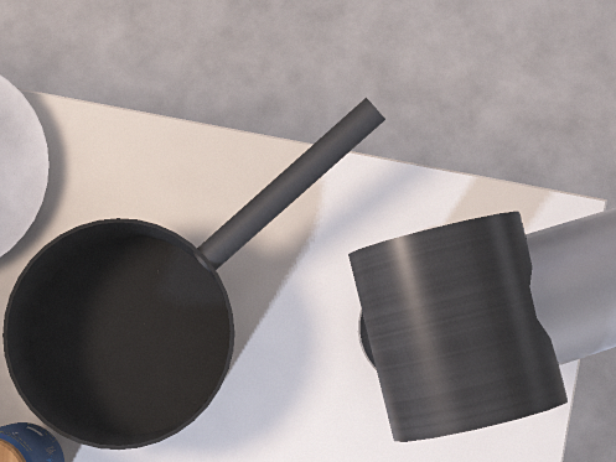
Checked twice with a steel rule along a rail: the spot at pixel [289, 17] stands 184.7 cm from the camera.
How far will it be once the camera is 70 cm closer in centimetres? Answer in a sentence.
It works out to 114.7 cm.
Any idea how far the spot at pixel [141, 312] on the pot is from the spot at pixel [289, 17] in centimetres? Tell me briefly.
Straight line: 85.9 cm.
